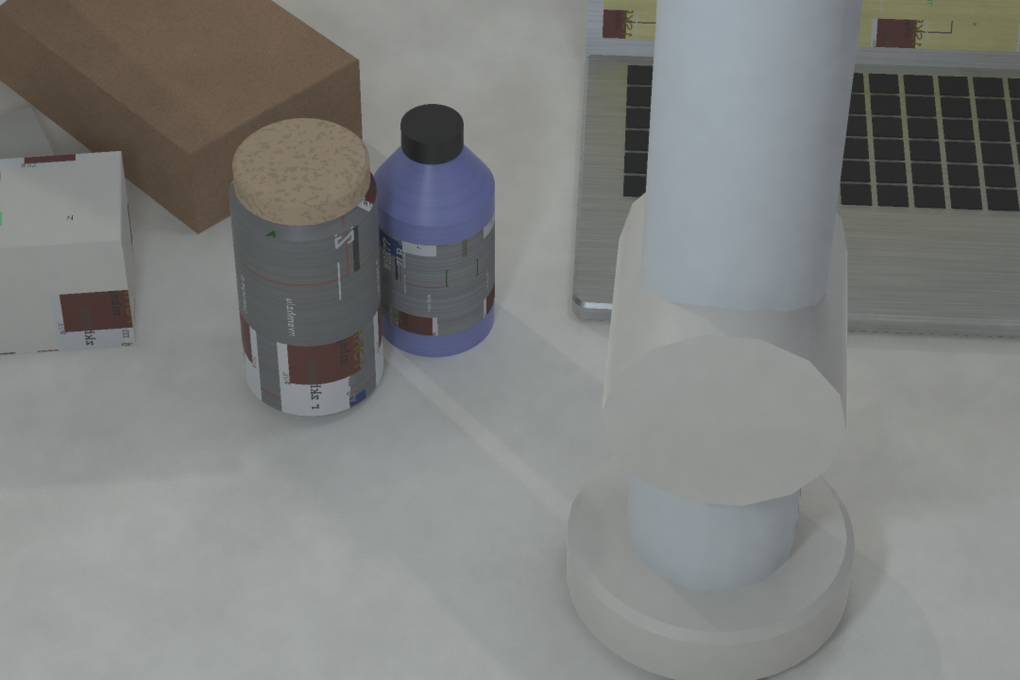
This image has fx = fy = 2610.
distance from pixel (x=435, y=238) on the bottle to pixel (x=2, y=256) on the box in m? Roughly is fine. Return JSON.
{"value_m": 0.2}

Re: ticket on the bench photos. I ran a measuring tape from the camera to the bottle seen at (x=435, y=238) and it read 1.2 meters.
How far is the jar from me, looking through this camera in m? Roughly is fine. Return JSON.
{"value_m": 1.2}

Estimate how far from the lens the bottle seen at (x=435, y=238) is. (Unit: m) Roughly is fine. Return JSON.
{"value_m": 1.2}

